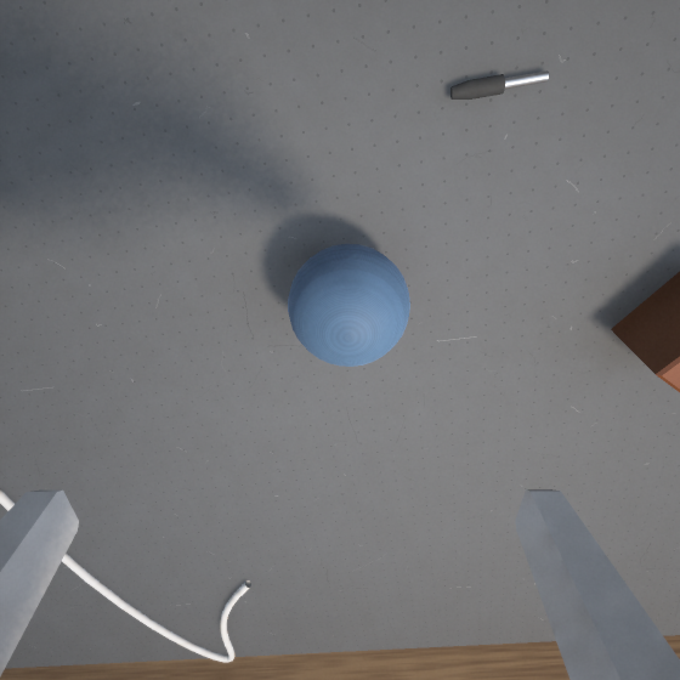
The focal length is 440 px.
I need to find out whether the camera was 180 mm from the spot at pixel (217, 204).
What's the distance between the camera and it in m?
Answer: about 0.209 m
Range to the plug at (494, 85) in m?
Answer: about 0.174 m
